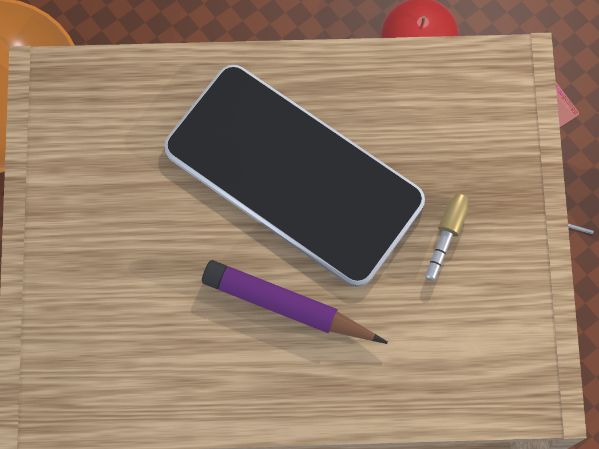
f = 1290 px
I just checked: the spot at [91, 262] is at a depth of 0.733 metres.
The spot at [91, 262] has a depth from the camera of 0.733 metres.
